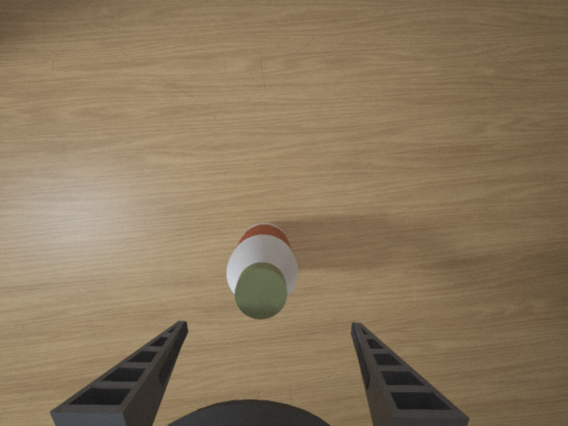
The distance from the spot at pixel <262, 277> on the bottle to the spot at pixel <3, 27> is 34cm.
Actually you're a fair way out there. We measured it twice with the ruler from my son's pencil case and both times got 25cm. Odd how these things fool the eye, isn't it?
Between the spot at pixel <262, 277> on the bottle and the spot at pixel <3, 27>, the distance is 25cm.
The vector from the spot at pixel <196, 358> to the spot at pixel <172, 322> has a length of 3.5cm.
